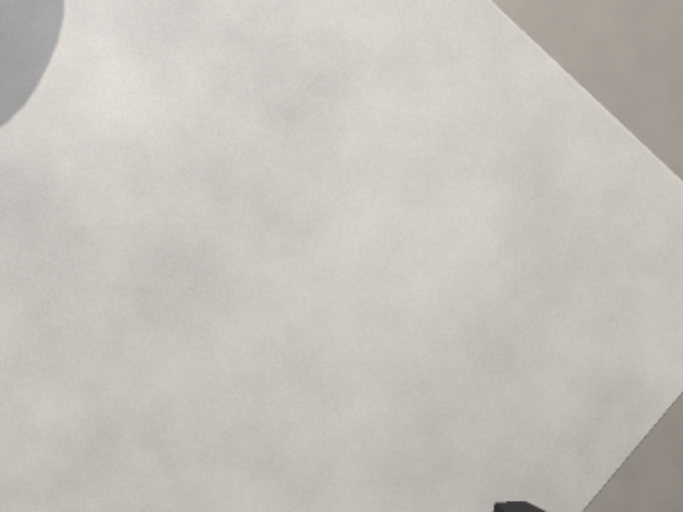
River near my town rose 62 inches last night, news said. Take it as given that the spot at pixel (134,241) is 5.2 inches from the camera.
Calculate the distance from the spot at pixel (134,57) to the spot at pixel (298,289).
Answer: 2.4 inches.
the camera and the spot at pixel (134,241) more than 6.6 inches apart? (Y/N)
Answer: N.
